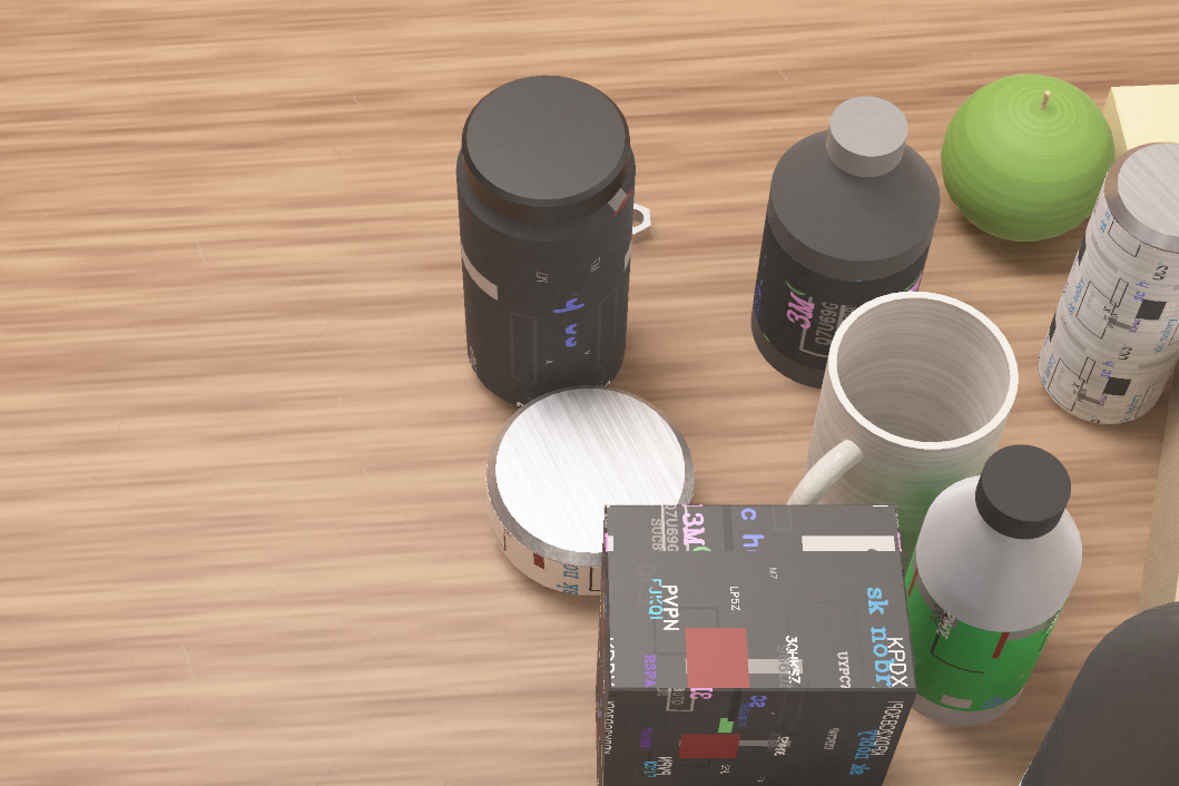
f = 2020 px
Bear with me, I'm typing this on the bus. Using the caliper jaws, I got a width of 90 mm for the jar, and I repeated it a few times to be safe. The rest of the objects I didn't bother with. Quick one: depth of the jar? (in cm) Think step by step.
True span ≈ 9.0 cm (as stated)
Endpoints: (461, 241), (630, 241)
Span in the image = 630 − 461 = 169 px
Distance from the camera = focal length × true span ÷ span in the image = 2020 × 9.0 ÷ 169 = 107.6 cm
